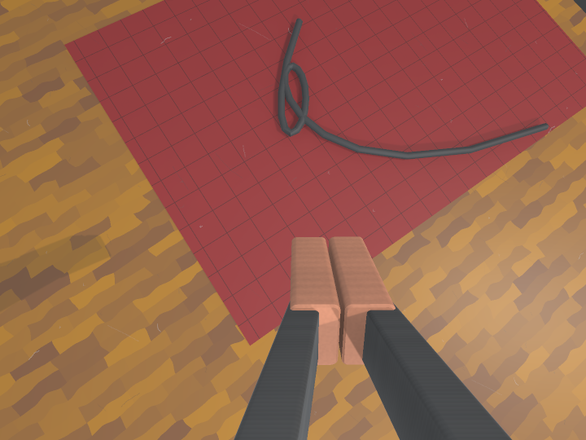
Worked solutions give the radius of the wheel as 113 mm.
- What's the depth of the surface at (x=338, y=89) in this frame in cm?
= 29.9
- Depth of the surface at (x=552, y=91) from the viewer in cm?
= 31.9
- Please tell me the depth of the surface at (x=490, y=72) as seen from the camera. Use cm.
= 31.7
